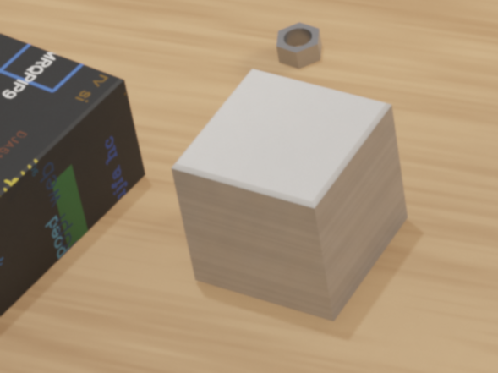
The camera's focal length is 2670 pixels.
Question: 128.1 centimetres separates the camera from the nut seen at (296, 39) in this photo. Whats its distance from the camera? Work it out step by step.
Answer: Distance = 128.1 cm, as given
Answer: 128.1 cm
